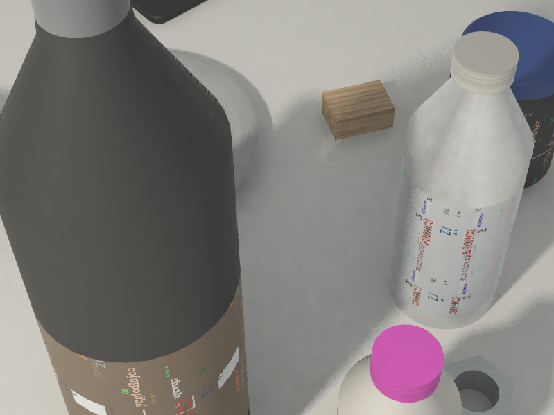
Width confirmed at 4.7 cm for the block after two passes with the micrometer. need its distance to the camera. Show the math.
Real span ≈ 4.7 cm, as given
Endpoints: (324, 117), (392, 102)
Span in pixels = √((392 - 324)² + (117 - 102)²) = 70 px
Focal length ≈ 990 px
Depth = focal length · real span / span in pixels = 990 · 4.7 / 70 = 66.5 cm
